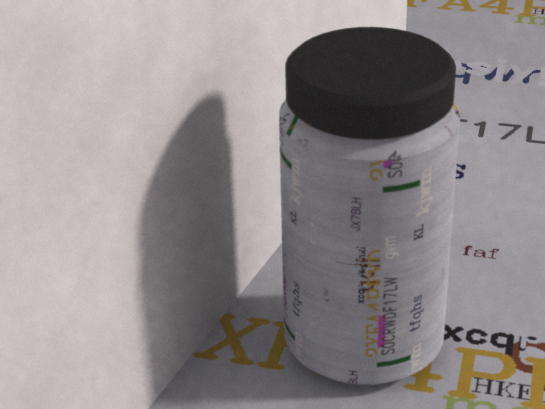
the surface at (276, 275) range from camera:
475 millimetres
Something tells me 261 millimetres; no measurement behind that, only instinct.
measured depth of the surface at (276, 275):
475 millimetres
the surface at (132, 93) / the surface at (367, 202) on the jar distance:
82 millimetres
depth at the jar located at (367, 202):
367 millimetres
